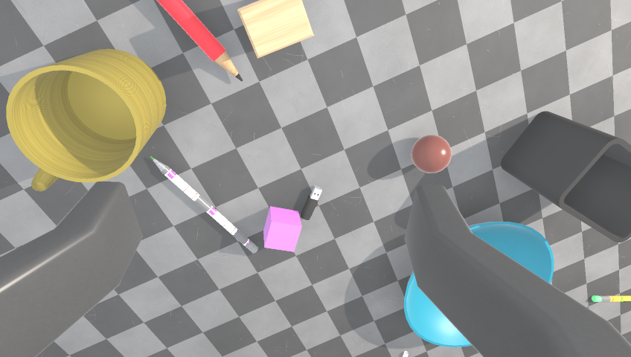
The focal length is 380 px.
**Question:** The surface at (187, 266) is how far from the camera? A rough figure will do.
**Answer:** 40 cm

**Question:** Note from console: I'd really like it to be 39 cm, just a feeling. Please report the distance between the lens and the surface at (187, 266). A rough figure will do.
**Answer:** 40 cm

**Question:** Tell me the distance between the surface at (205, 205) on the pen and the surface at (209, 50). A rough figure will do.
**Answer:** 15 cm

